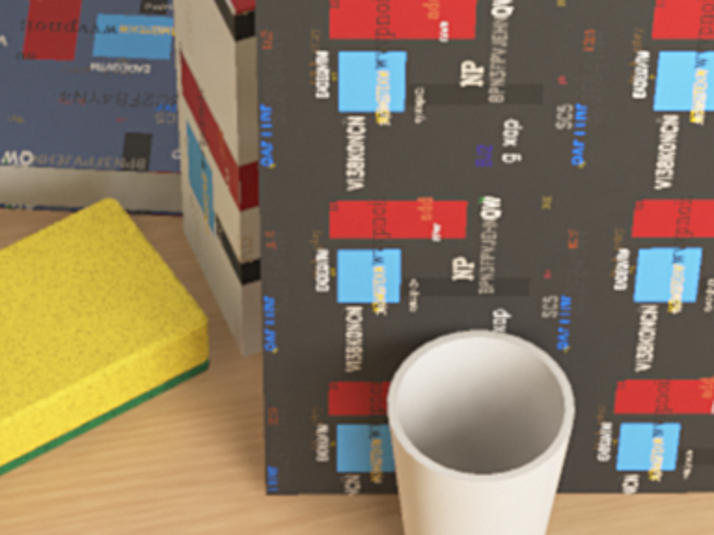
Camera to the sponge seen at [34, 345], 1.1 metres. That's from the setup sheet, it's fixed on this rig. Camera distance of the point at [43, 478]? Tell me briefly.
The camera is 1.1 metres from the point at [43, 478].
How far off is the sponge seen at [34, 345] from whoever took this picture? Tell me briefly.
I'll go with the given 1.1 metres.
